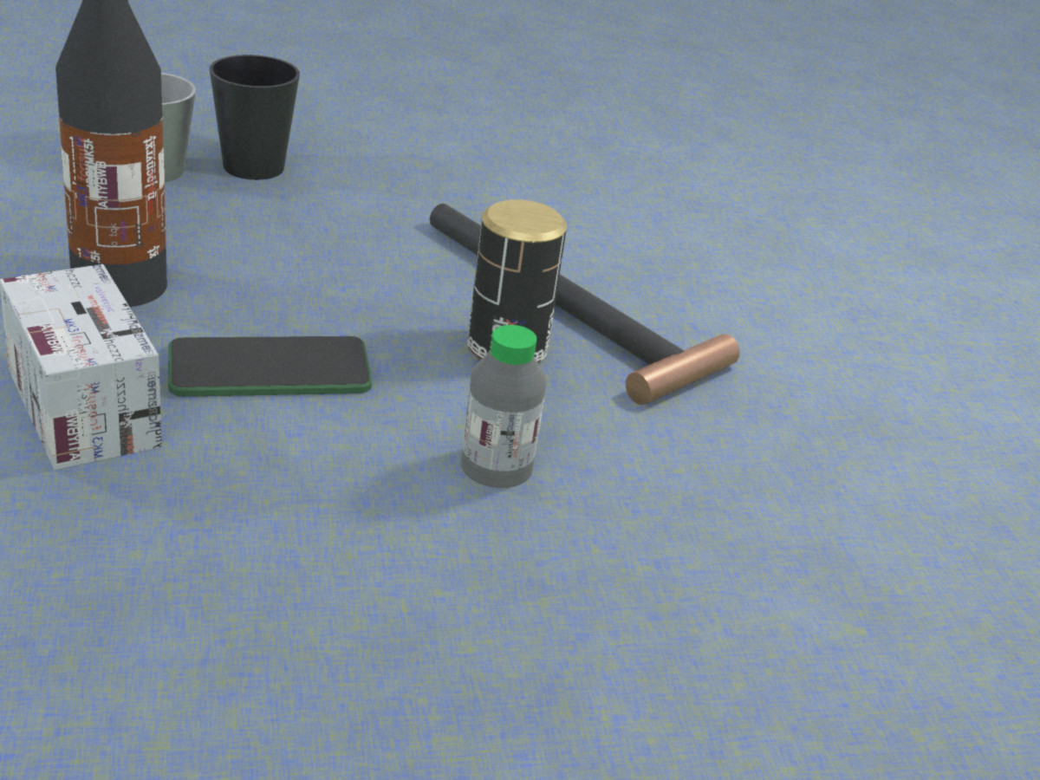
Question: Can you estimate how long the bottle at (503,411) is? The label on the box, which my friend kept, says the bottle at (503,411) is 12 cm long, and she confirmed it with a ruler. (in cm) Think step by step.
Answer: True size = 12.0 cm (given)
Answer: 12.0 cm
